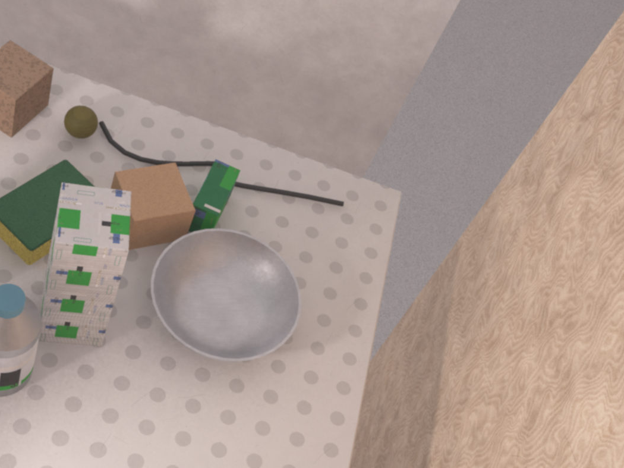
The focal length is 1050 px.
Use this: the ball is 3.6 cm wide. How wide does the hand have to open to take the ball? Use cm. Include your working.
Actual span ≈ 3.6 cm, as given
There's nothing to calculate: the width is 3.6 cm.
